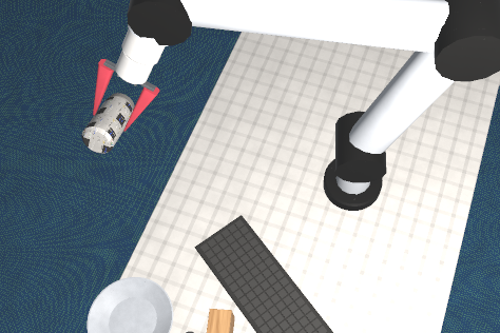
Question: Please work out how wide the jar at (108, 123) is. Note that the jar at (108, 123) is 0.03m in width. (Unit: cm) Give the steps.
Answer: True size ≈ 3.0 cm (as stated)
No estimate is needed, so the answer is 3.0 cm.
